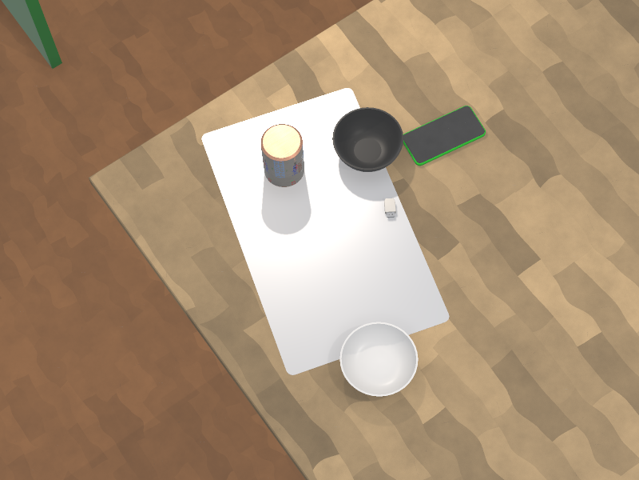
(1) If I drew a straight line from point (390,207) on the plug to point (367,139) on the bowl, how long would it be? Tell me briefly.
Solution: Roughly 0.15 m.
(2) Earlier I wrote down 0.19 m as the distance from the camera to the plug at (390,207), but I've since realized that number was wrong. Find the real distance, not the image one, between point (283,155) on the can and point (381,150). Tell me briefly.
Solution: Somewhere around 0.21 m.
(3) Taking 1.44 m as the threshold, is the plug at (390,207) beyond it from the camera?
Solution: Yes.
